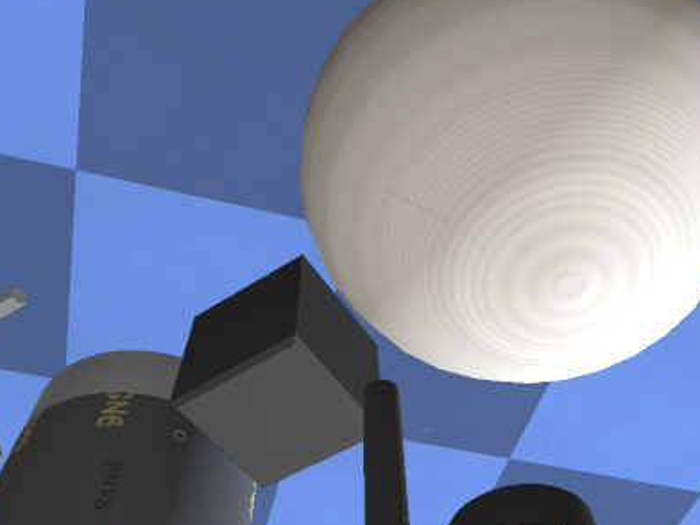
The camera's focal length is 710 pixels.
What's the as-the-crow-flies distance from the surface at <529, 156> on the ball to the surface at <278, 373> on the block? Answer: Approximately 0.075 m.
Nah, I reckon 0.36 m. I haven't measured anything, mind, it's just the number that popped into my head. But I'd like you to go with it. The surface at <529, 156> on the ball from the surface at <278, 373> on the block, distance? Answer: I'd say 0.075 m.
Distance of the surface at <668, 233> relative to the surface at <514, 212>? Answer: Estimated: 0.019 m.
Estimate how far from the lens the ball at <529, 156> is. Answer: Roughly 0.078 m.
